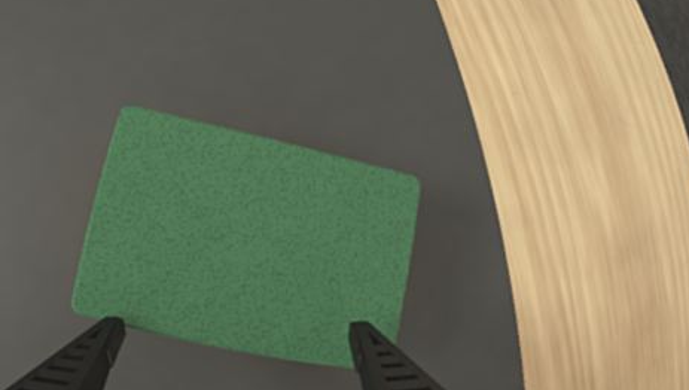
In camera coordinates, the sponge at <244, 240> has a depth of 13.9 cm.
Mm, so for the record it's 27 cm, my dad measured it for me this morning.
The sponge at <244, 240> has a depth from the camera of 27 cm.
